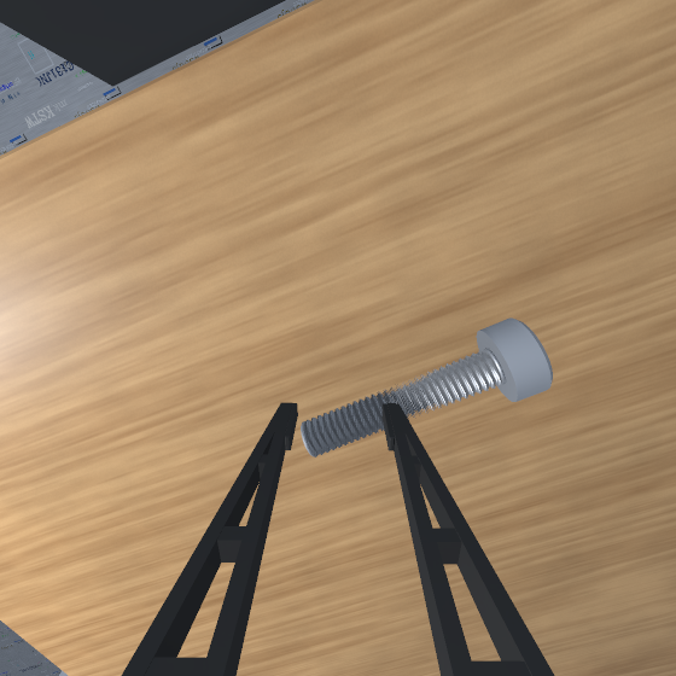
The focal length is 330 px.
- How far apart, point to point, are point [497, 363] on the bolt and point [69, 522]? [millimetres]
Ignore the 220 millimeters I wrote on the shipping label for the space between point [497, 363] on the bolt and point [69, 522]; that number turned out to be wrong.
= 281
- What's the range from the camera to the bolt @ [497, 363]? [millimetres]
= 156
